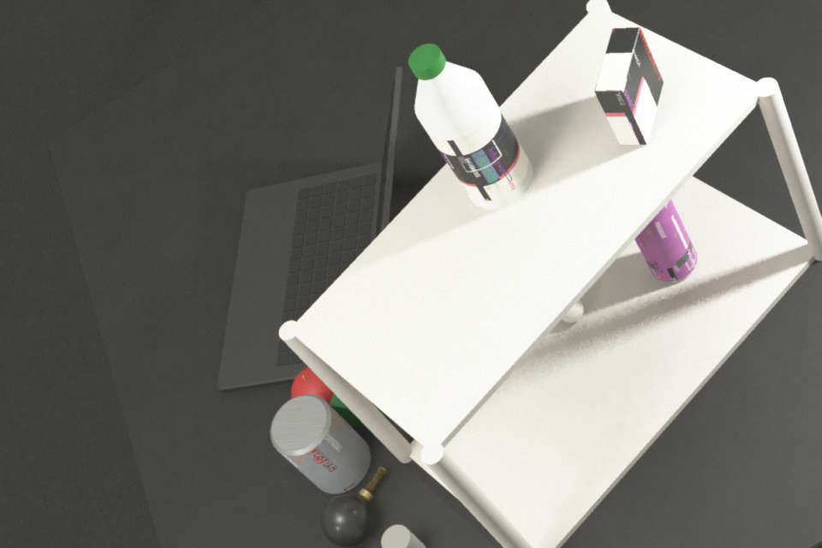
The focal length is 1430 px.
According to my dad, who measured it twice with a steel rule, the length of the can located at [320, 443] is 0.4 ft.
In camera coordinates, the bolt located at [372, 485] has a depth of 5.1 ft.
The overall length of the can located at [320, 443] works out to 0.4 ft.
